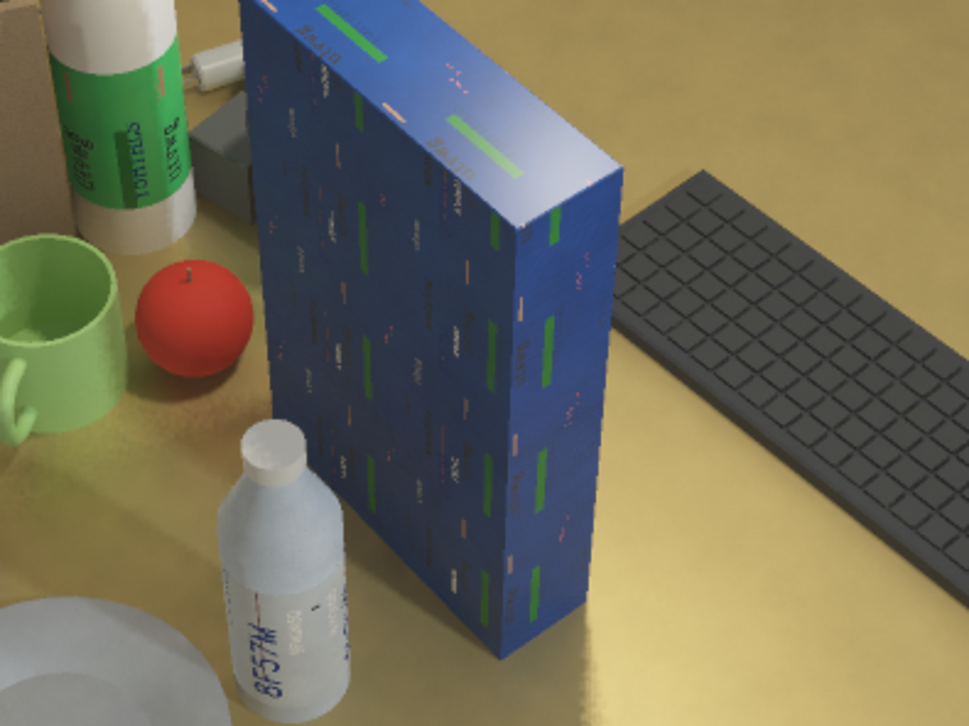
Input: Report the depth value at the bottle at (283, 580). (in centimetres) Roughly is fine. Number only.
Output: 110
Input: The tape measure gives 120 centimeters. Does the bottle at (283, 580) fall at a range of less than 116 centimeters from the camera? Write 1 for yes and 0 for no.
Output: 0
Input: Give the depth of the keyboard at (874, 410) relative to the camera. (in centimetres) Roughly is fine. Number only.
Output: 143
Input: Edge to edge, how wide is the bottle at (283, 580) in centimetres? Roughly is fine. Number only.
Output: 6
